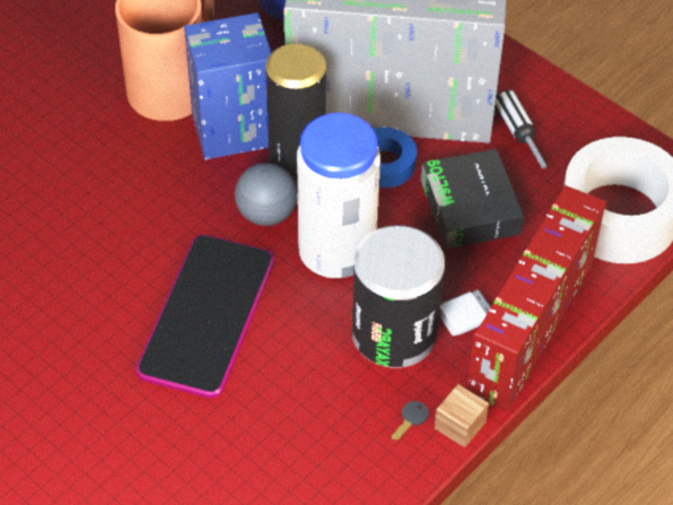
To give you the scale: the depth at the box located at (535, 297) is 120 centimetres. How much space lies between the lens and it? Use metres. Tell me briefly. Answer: Depth: 1.2 m.
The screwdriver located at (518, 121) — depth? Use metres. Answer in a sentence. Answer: The camera is 1.39 m from the screwdriver located at (518, 121).
